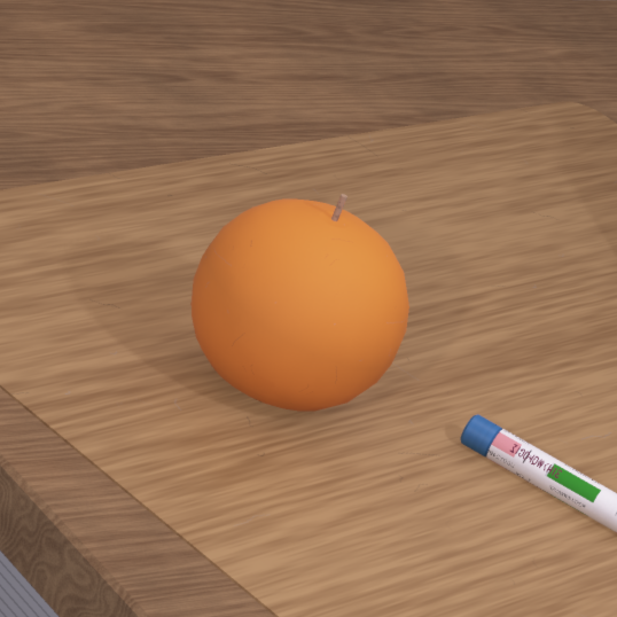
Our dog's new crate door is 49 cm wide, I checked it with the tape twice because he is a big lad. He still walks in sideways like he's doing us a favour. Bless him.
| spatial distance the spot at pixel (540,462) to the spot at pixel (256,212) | 14.3 cm |
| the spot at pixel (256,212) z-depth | 121.2 cm |
